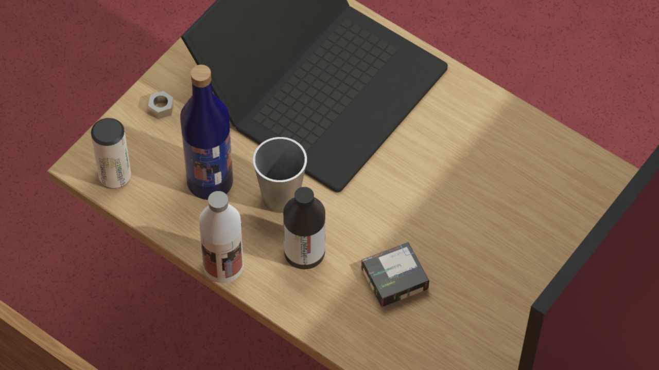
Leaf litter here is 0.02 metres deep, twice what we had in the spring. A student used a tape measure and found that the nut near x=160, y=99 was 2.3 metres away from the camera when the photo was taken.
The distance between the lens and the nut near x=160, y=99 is 2.3 metres.
